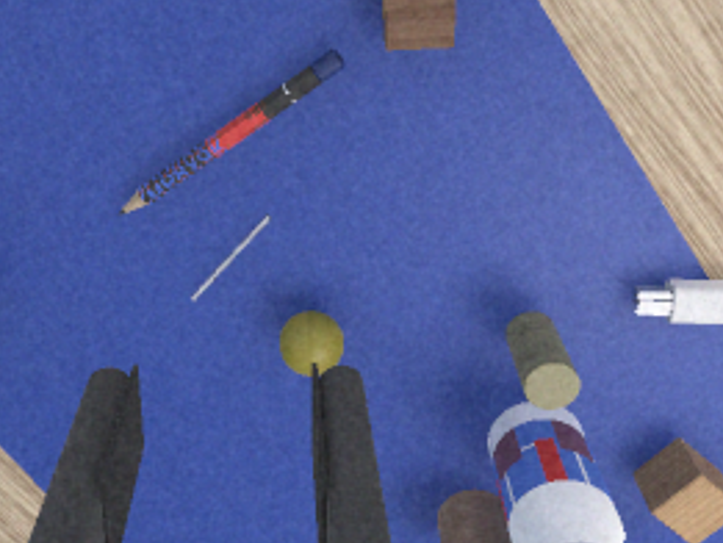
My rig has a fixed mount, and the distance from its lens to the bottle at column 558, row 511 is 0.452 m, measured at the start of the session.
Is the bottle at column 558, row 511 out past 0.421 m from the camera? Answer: yes
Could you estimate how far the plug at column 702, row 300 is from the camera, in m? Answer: 0.483
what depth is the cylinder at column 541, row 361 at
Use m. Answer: 0.457
